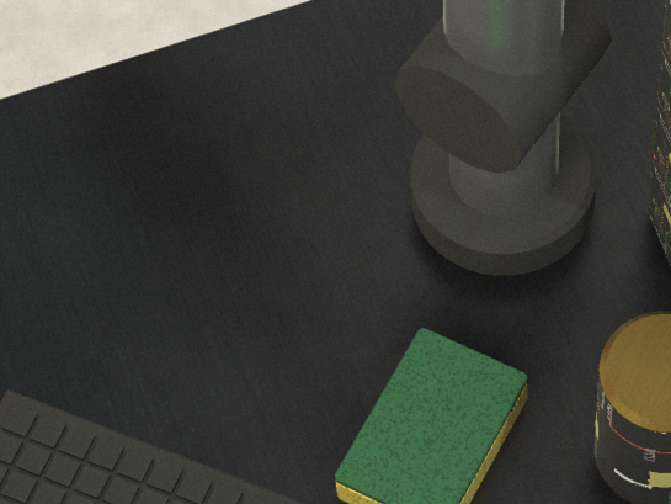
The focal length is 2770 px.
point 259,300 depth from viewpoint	1.68 meters
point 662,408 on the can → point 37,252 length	0.42 meters
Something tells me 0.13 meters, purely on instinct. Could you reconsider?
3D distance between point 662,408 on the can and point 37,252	0.42 meters
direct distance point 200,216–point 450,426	0.22 meters
